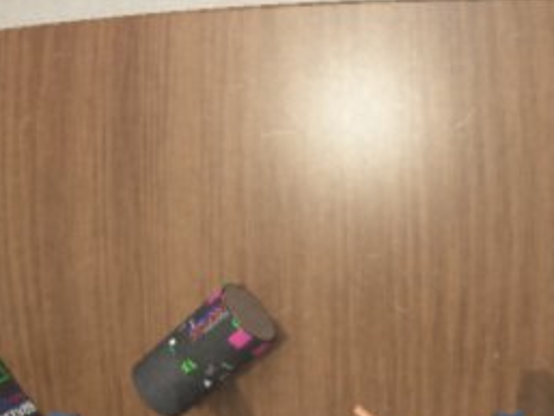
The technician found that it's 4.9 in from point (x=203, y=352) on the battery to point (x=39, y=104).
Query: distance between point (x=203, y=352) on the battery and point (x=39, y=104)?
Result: 4.9 in
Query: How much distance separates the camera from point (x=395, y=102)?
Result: 8.1 in
